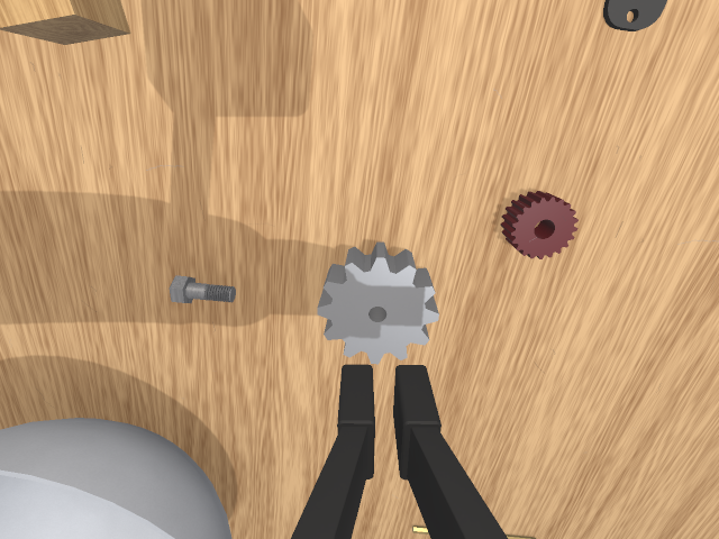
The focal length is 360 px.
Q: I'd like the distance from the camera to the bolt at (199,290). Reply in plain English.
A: It's roughly 16.7 cm from the lens.
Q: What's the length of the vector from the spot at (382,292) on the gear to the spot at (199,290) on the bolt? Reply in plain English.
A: approx 8.6 cm
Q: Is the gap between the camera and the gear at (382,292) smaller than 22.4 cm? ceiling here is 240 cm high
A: Yes
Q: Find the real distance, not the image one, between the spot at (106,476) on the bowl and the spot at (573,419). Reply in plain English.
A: The distance is about 23 cm.
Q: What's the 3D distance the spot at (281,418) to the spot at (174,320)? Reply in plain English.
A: That's roughly 8.2 cm.
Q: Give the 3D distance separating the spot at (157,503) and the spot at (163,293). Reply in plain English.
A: Straight line: 9.3 cm.
